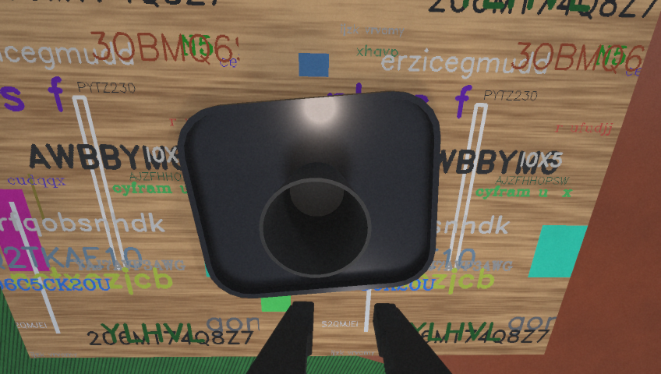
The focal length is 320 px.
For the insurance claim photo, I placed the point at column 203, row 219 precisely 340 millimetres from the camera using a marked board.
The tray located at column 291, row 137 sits 314 millimetres from the camera.
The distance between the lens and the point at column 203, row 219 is 340 millimetres.
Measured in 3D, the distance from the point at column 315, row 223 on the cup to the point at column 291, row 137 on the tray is 91 millimetres.
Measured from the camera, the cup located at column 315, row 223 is 330 millimetres away.
